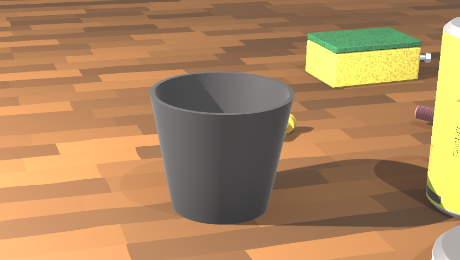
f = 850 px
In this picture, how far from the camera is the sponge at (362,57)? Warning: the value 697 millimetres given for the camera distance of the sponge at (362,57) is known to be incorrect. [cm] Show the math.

Real span ≈ 11.2 cm
Edges: (306, 61), (420, 53)
Span in the image = √((420 − 306)² + (61 − 53)²) = 114 px
Depth = focal length × real span ÷ span in the image = 850 × 11.2 ÷ 114 = 83.5 cm
